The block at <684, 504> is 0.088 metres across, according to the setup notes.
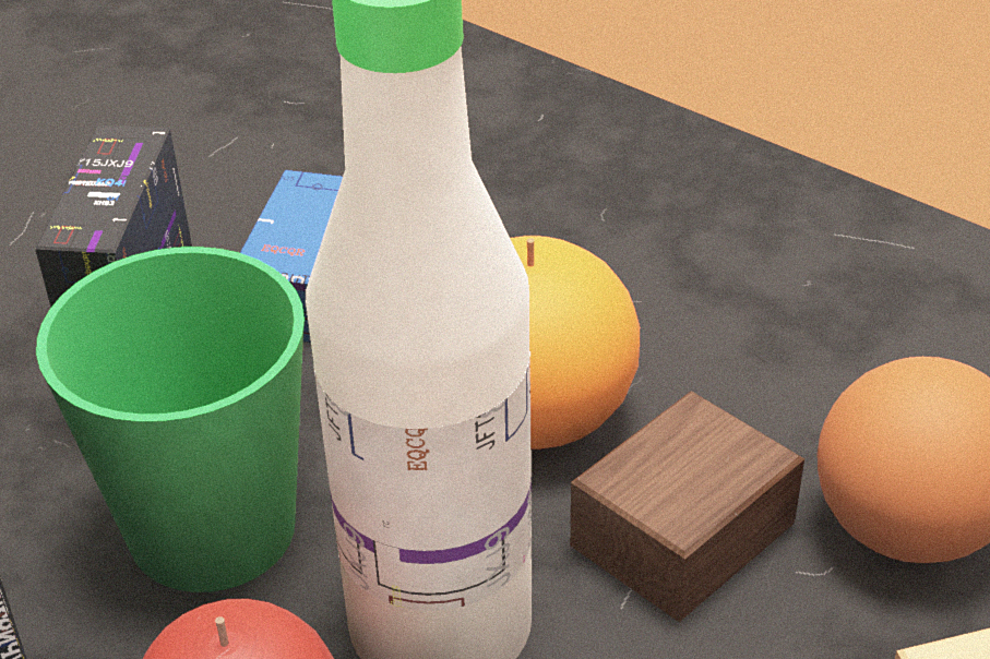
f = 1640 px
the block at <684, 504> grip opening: 0.088 metres.
